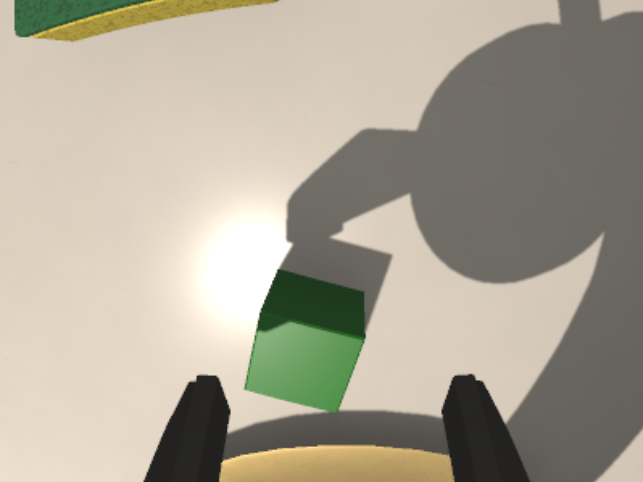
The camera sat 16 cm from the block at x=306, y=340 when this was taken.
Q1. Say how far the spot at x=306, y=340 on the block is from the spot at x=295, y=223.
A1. 5.5 cm

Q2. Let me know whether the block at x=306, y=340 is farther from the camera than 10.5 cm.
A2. yes

